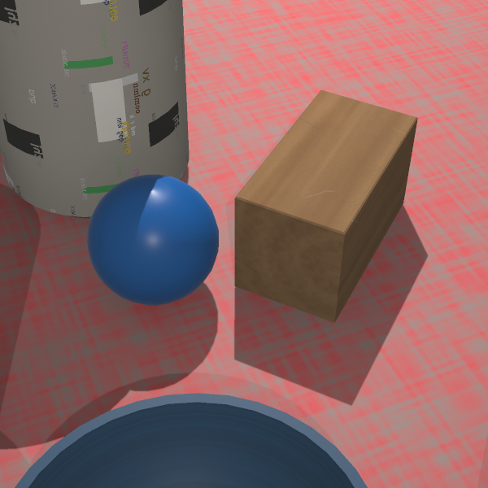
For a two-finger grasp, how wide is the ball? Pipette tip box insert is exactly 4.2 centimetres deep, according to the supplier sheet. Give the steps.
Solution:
Distance from the camera ≈ 28.7 cm
Edge pixels: (87, 239), (218, 239)
Apparent size = 218 - 87 = 131 px
Focal length ≈ 900 px
Actual size = distance from the camera × apparent size / focal length = 28.7 × 131 / 900 = 4.2 cm
